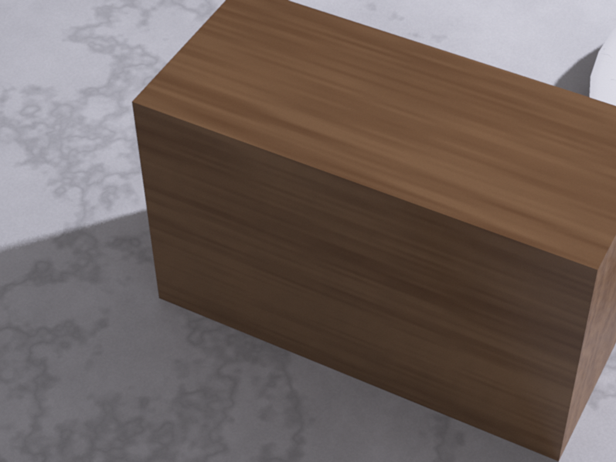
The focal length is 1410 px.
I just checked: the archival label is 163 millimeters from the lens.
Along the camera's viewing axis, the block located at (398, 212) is 373 millimeters out.
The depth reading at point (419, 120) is 390 millimeters.
